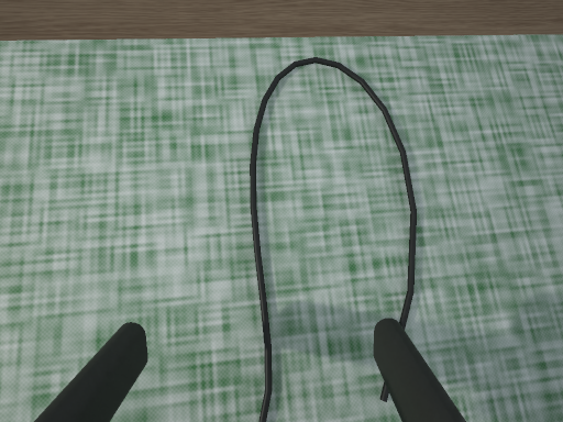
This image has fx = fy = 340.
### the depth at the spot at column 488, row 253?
roughly 0.193 metres

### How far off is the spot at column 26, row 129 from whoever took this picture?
roughly 0.183 metres

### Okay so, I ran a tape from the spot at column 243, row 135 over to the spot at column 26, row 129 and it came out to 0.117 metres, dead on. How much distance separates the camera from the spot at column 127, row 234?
roughly 0.175 metres

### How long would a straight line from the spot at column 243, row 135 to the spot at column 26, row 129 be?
0.117 metres

